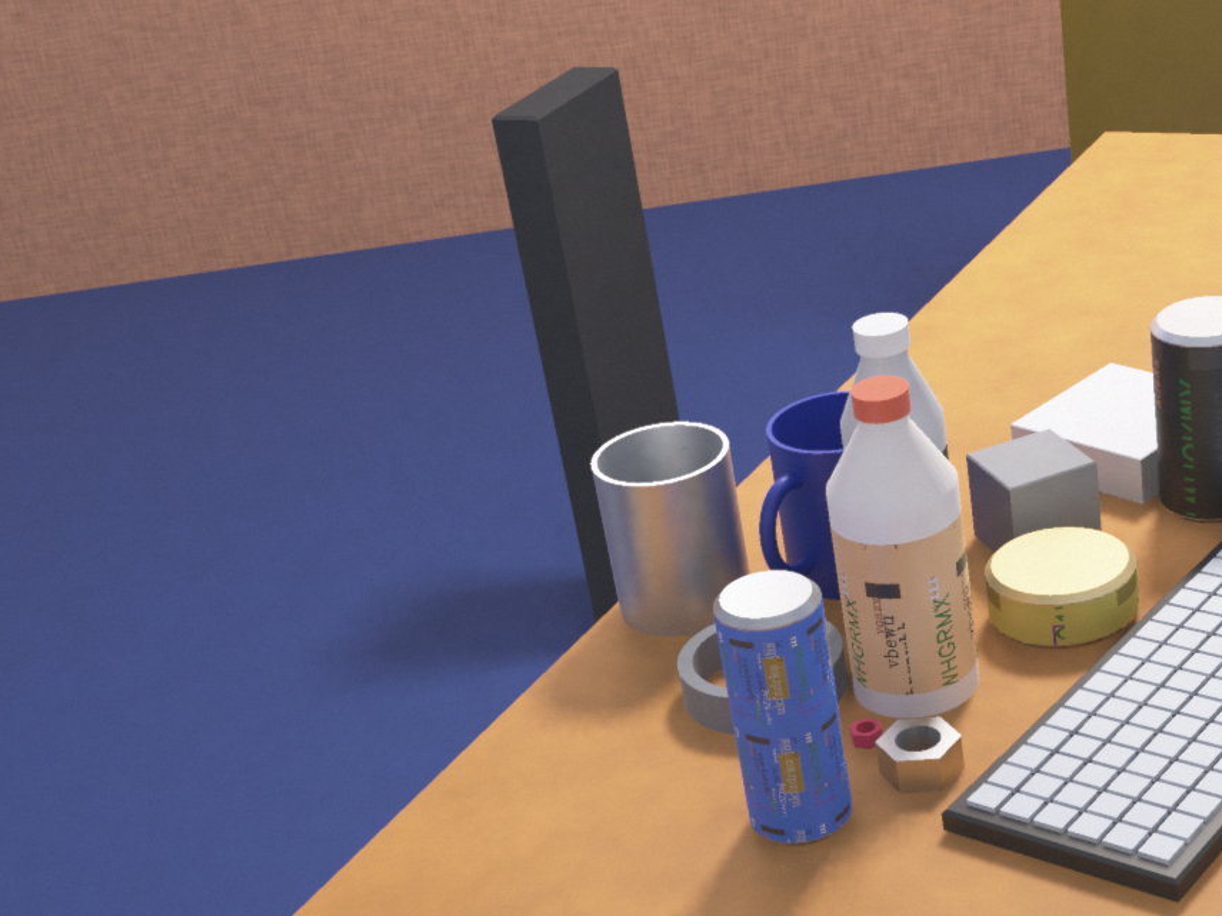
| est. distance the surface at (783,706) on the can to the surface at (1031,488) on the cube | 296 mm |
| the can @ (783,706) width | 52 mm |
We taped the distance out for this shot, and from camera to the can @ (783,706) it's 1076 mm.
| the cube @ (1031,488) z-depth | 1298 mm |
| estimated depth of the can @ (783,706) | 1076 mm |
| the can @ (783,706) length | 140 mm |
